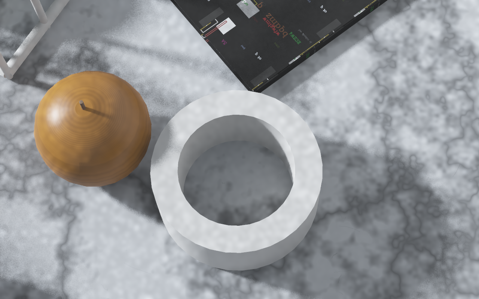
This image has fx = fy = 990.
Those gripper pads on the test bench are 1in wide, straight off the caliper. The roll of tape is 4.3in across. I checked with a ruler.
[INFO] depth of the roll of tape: 26.2in
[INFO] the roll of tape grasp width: 4.3in
